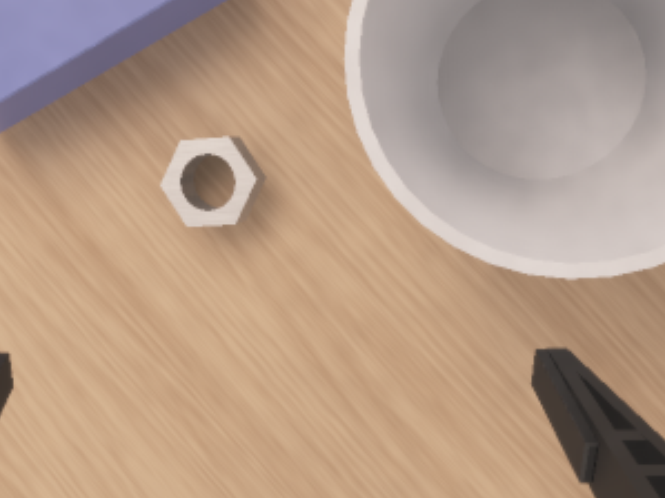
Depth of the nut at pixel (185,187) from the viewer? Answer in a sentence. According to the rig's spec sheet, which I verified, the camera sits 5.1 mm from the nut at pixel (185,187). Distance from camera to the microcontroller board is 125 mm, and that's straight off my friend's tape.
Roughly 264 mm. The 5.1 mm figure must have the wrong number or unit.
